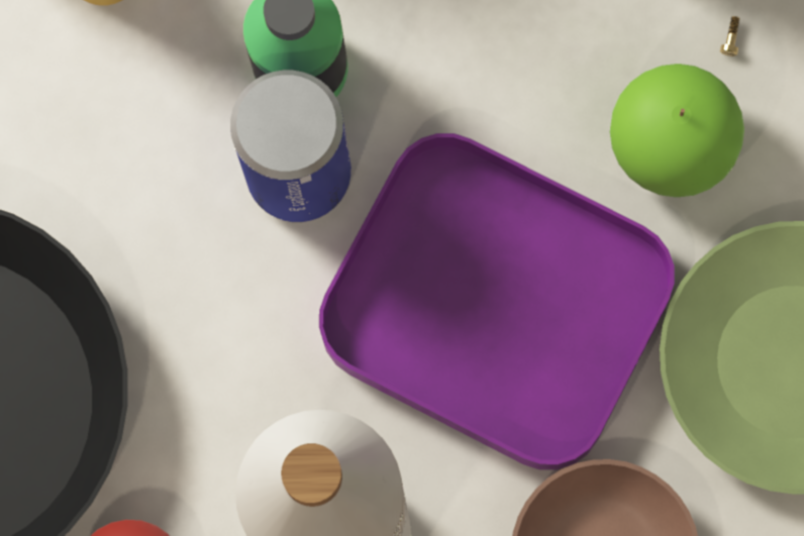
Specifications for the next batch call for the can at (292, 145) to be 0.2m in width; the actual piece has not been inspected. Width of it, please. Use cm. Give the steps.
Depth ≈ 163.6 cm
Edge pixels: (241, 163), (343, 129)
Span in the image = √((343 − 241)² + (163 − 129)²) = 108 px
Focal length ≈ 2820 px
Real span = depth × span in the image ÷ focal length = 163.6 × 108 ÷ 2820 = 6.3 cm
